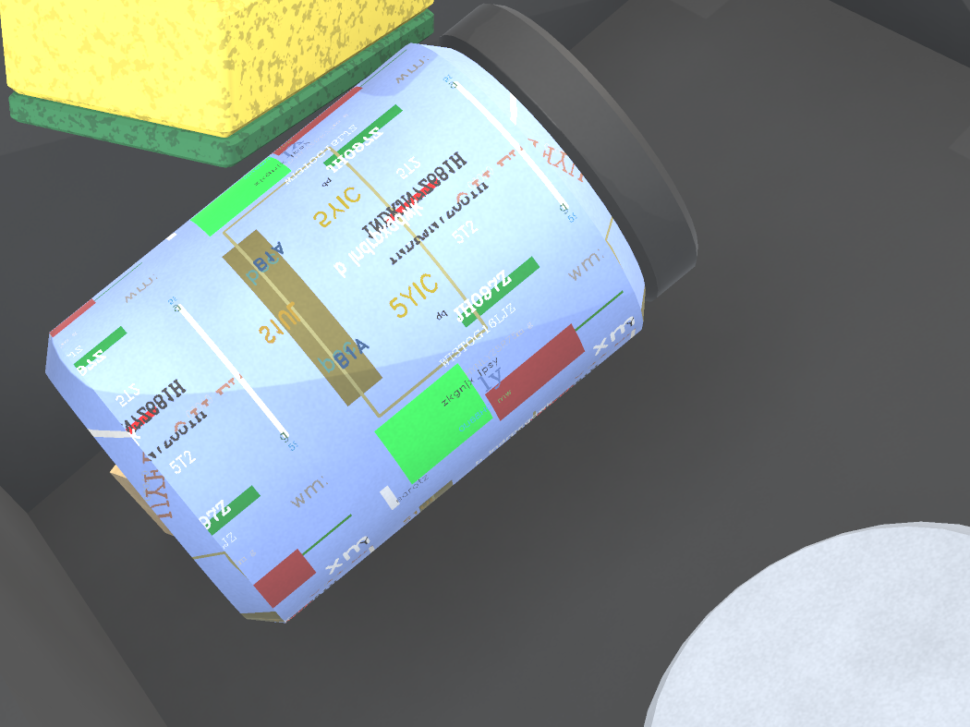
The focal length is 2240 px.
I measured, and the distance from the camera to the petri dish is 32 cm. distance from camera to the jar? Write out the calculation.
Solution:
True size ≈ 7.8 cm
Endpoints: (265, 159), (498, 446)
Size in pixels = √((498 − 265)² + (446 − 159)²) = 370 px
Distance from the camera = focal length × true size ÷ size in pixels = 2240 × 7.8 ÷ 370 = 47.2 cm
